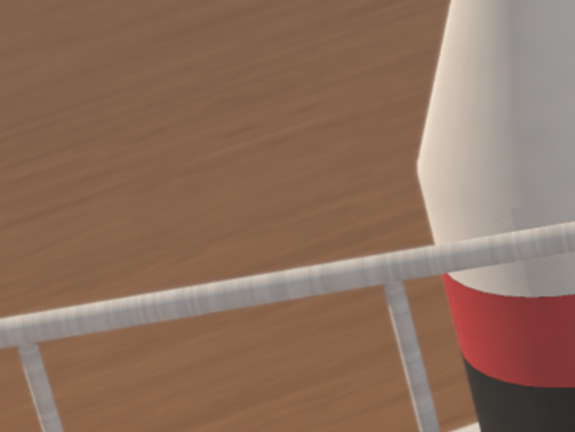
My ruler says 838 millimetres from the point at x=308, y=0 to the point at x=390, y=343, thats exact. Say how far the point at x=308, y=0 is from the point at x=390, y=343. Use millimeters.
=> 838 millimetres
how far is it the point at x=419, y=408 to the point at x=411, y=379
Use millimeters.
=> around 6 millimetres
